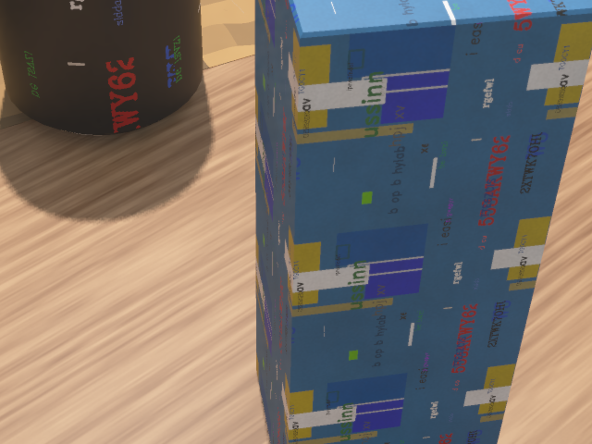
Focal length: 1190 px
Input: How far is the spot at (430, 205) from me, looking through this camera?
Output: around 29cm
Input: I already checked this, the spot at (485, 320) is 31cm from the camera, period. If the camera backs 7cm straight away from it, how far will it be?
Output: 38cm
